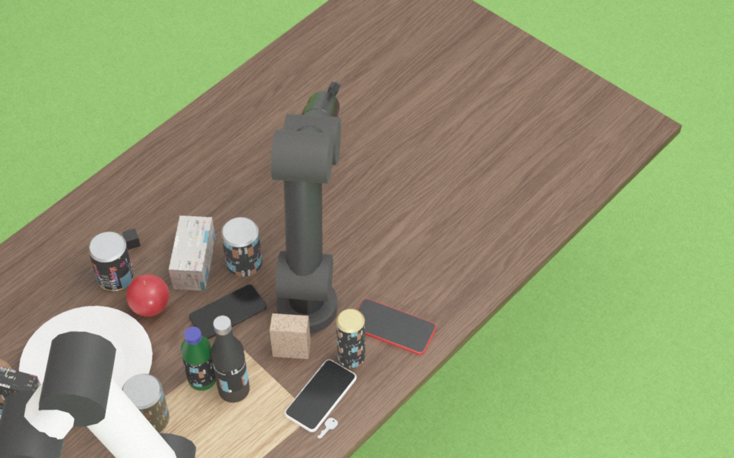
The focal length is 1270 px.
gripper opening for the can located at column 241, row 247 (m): 0.07
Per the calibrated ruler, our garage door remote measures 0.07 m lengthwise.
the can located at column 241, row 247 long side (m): 0.12
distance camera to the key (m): 2.36
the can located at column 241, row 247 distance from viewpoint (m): 2.49
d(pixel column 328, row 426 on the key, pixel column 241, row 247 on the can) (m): 0.4
